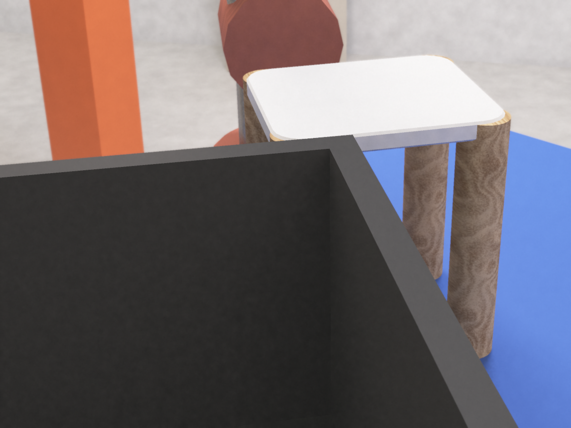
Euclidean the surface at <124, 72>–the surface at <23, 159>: 80 cm
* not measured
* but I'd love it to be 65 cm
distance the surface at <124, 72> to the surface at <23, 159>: 80 cm
